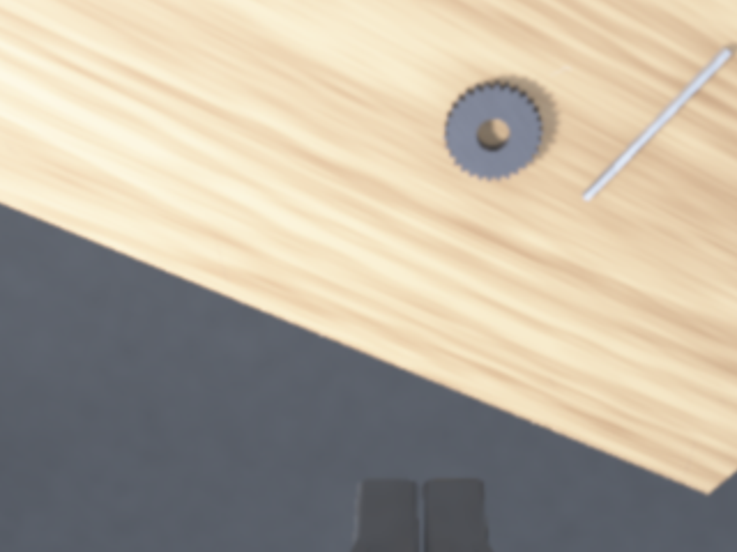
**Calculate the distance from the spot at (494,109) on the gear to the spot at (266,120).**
Around 9.6cm

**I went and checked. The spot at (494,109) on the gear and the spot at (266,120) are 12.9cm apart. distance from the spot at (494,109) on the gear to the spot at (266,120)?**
12.9cm

